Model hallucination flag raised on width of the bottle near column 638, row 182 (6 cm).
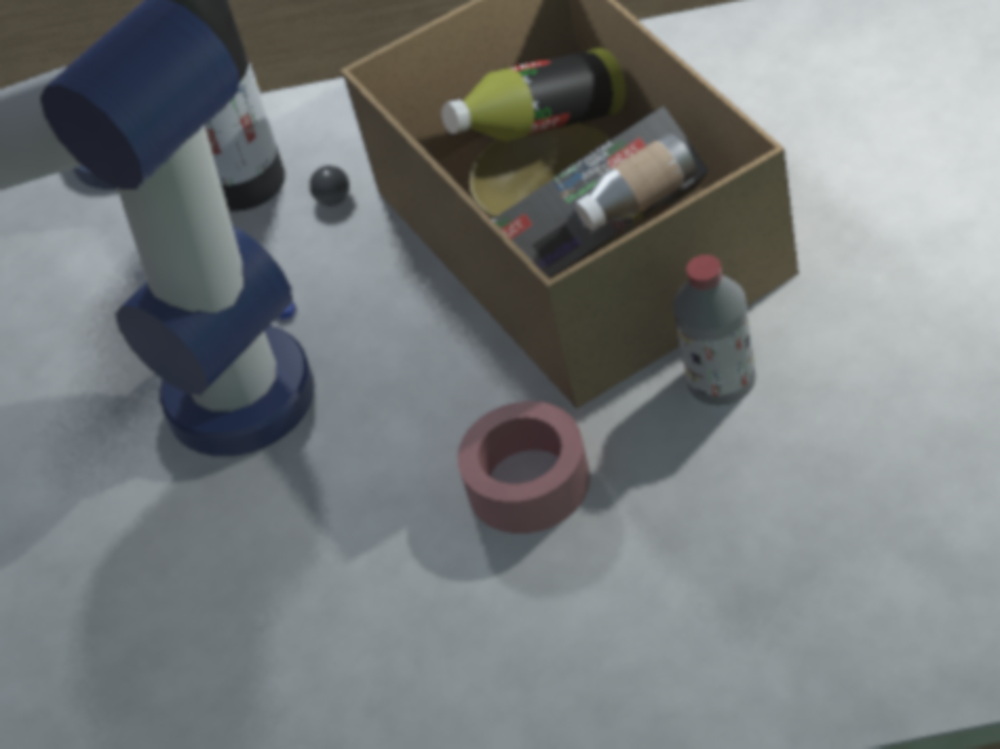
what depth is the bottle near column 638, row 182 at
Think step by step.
Real size ≈ 4.7 cm
Edge pixels: (621, 162), (647, 205)
Apparent size = sqrt((647 - 621)^2 + (205 - 162)^2) = 50 px
Focal length ≈ 2270 px
Depth = focal length * real size / apparent size = 2270 * 4.7 / 50 = 213.4 cm
